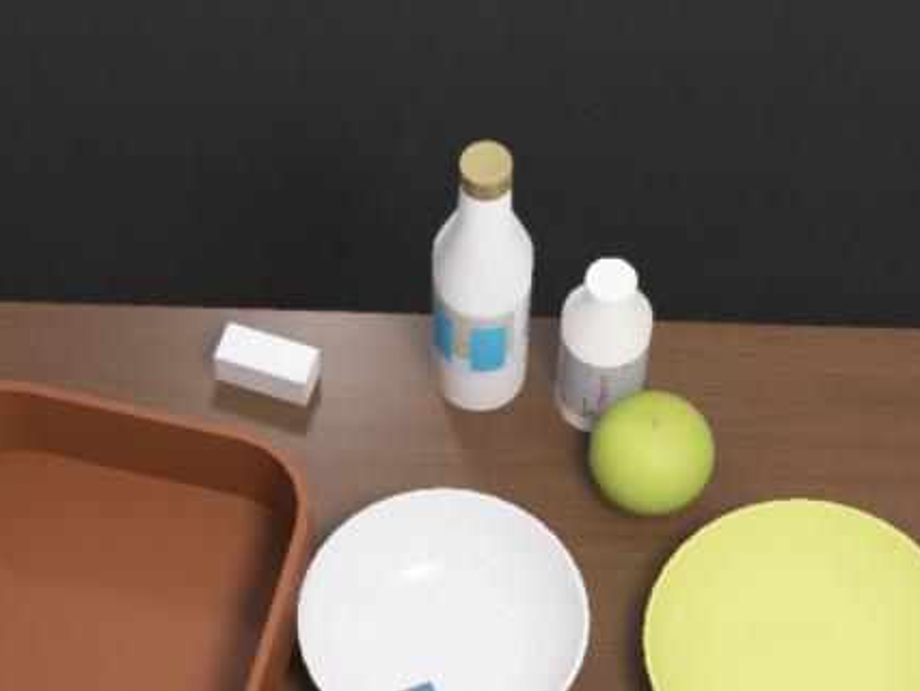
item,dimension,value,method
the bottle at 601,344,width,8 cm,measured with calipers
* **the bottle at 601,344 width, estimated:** 8 cm
